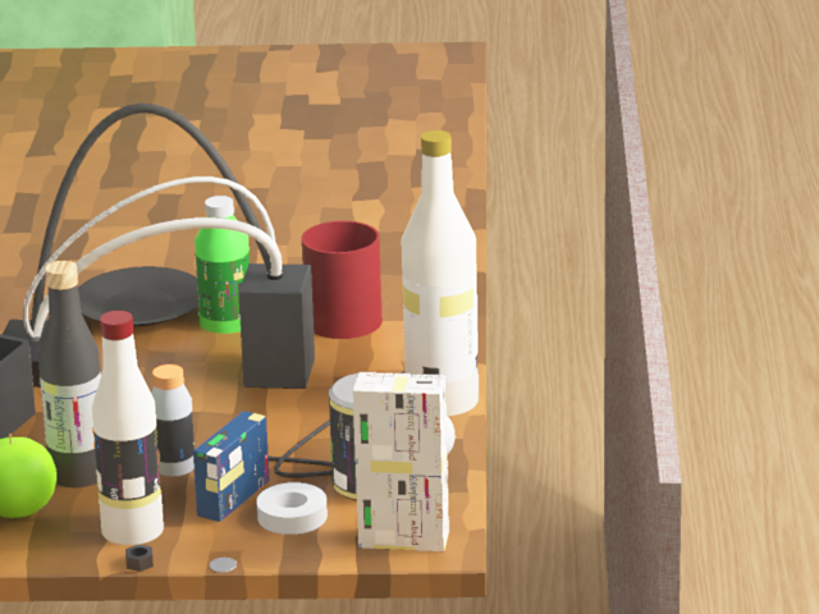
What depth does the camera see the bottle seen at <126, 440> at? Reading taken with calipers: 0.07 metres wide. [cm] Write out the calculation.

True span: about 7.0 cm, as given
Edges: (94, 430), (155, 425)
Apparent span = sqrt((155 - 94)^2 + (430 - 425)^2) = 61 px
Focal length: about 2960 px
Depth = focal length * true span / apparent span = 2960 * 7.0 / 61 = 339.7 cm
